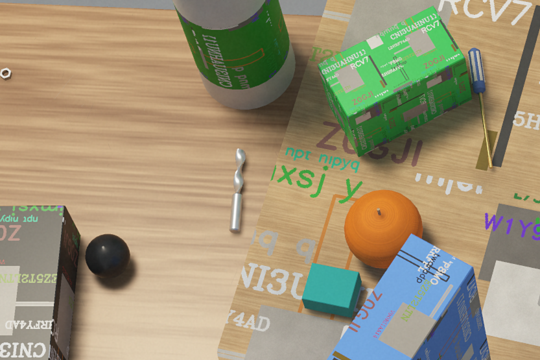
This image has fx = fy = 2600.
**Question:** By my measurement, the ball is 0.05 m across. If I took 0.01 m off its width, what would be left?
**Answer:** 0.04 m

